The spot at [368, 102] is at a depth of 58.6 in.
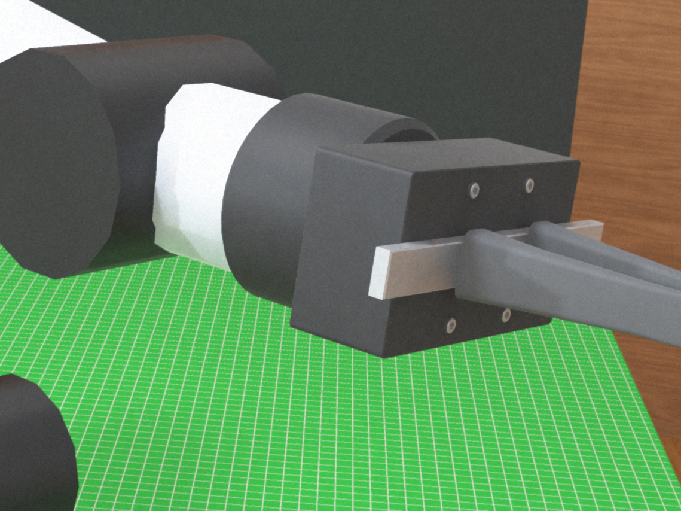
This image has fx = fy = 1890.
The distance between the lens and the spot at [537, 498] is 35.4 in.
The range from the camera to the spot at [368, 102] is 58.6 in.
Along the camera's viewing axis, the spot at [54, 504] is 24.3 in out.
